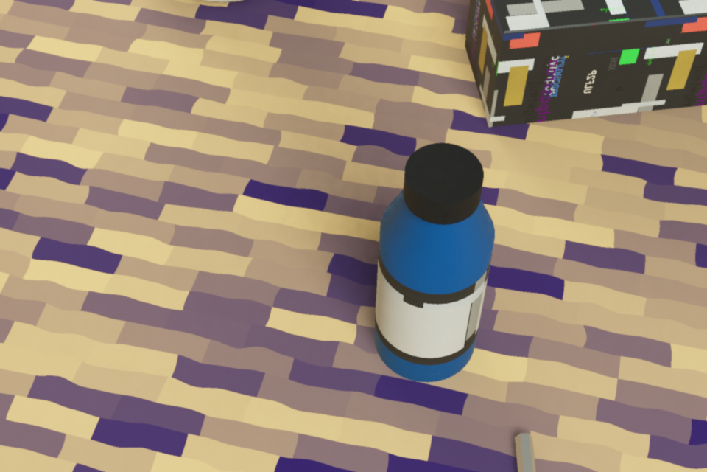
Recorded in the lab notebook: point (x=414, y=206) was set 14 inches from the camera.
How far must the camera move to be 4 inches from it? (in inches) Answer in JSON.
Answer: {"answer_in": 10}
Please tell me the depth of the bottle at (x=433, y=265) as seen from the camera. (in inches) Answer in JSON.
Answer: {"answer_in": 14}
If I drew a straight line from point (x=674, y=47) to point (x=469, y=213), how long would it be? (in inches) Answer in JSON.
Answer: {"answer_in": 7}
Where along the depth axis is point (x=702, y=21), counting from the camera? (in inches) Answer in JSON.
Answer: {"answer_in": 18}
